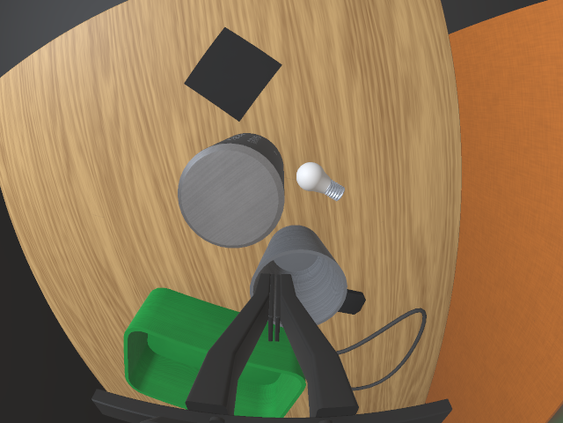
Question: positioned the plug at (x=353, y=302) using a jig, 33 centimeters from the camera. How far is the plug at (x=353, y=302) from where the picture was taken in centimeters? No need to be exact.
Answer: 33

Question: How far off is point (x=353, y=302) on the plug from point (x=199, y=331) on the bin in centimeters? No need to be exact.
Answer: 18

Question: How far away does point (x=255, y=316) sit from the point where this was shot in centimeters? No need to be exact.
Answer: 12

